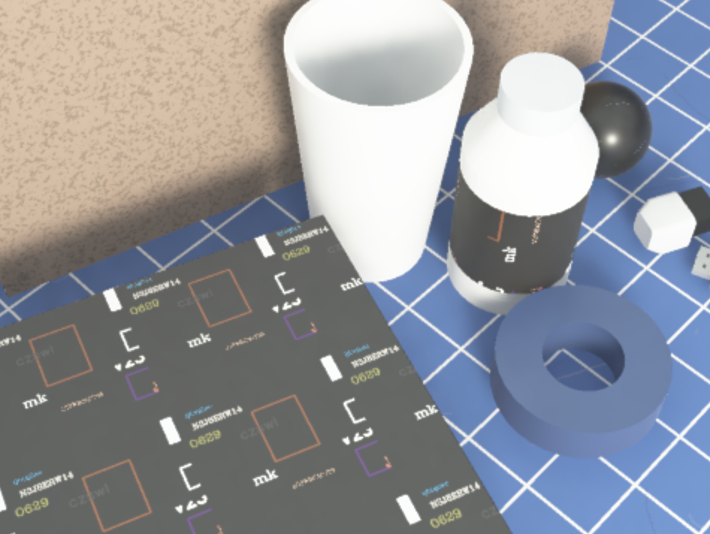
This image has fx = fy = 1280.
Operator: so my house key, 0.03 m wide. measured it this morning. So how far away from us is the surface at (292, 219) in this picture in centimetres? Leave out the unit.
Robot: 55.5
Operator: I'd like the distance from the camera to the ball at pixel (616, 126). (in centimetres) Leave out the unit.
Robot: 54.1
